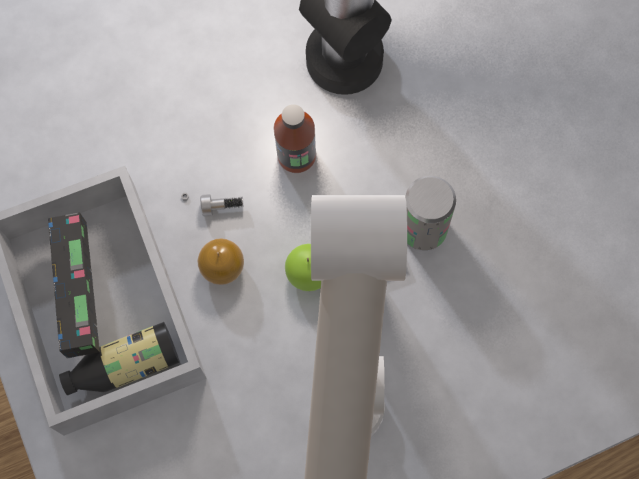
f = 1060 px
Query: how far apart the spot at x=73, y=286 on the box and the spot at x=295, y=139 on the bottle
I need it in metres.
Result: roughly 0.35 metres
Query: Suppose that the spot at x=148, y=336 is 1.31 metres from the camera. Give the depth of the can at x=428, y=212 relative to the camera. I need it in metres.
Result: The camera is 1.29 metres from the can at x=428, y=212.
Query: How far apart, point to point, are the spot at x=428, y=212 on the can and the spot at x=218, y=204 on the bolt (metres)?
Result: Straight line: 0.29 metres.
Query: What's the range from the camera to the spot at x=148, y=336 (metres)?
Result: That's 1.31 metres.
